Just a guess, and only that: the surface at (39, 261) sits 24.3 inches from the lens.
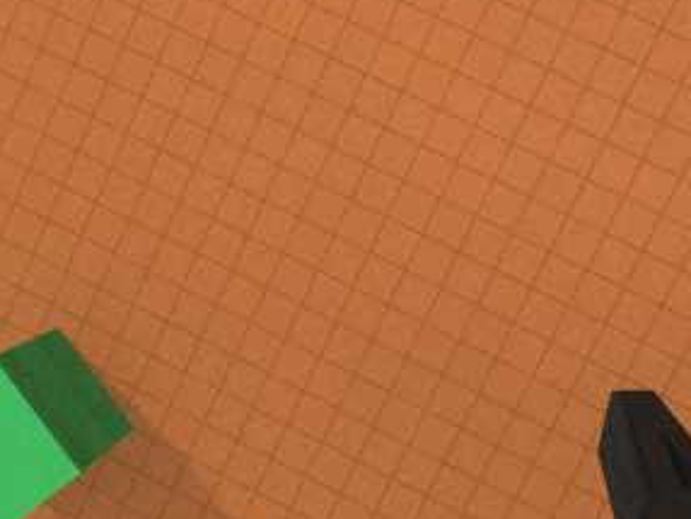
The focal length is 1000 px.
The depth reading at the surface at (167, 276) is 11.8 inches.
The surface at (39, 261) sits 12.1 inches from the camera.
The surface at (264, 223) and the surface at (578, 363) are 3.9 inches apart.
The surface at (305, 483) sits 11.9 inches from the camera.
